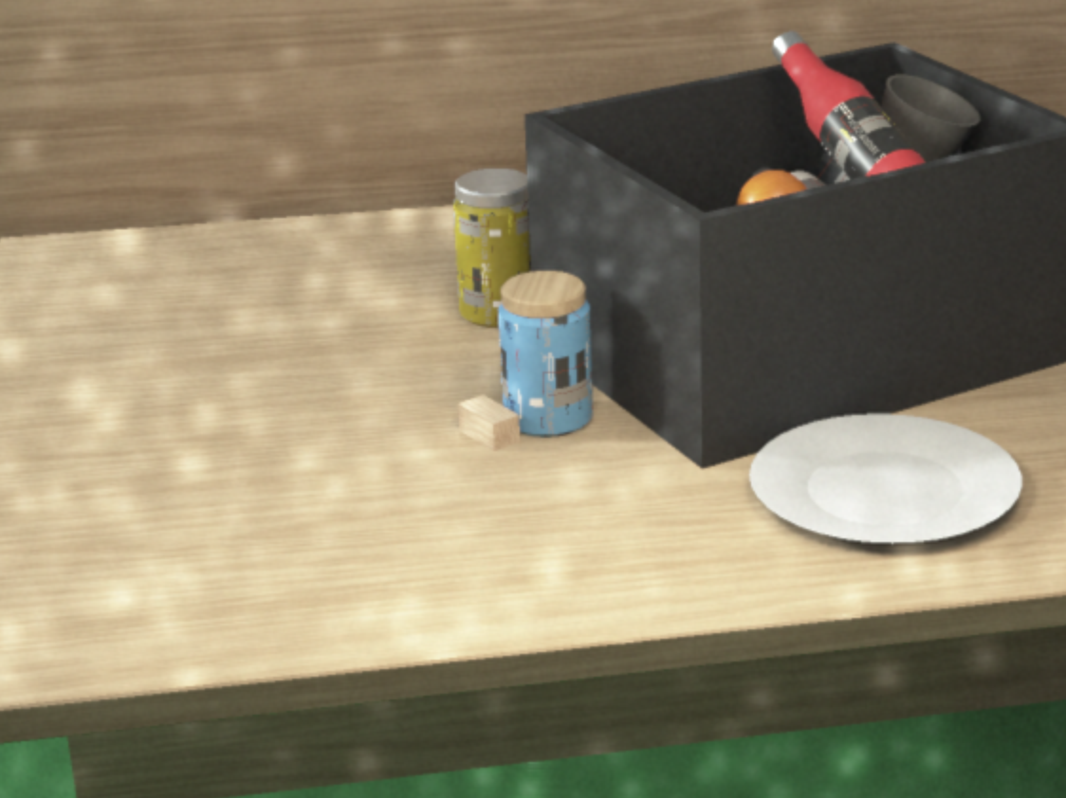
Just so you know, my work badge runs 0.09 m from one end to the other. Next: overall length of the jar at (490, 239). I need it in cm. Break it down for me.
Distance from the camera ~ 210.7 cm
Edges: (489, 169), (496, 326)
Span in the image = sqrt((496 - 489)**2 + (326 - 169)**2) = 157 px
Focal length ~ 2280 px
Real span = distance from the camera * span in the image / focal length = 210.7 * 157 / 2280 = 14.5 cm
